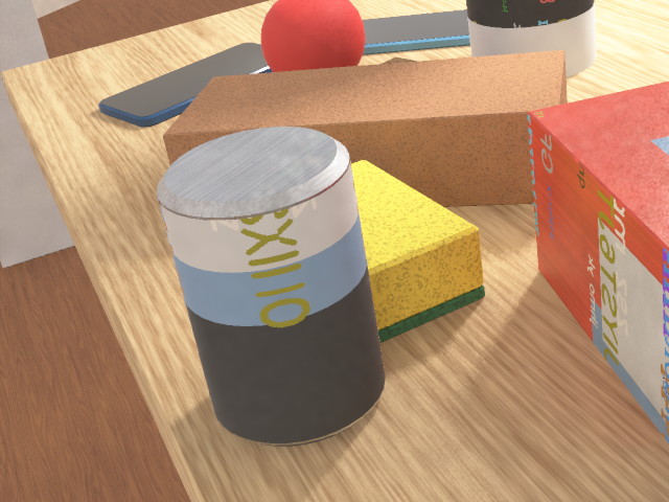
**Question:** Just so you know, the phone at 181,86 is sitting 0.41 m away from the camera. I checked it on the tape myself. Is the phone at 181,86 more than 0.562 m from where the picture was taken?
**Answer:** no

